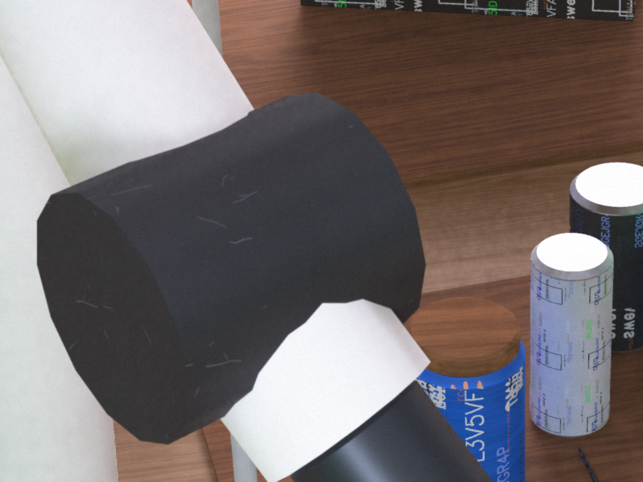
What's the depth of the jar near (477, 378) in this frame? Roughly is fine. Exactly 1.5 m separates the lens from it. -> 1.5 m
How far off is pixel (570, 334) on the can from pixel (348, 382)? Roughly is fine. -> 0.78 m
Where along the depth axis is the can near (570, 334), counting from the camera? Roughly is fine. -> 1.6 m
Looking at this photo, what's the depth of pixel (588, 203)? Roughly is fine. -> 1.68 m
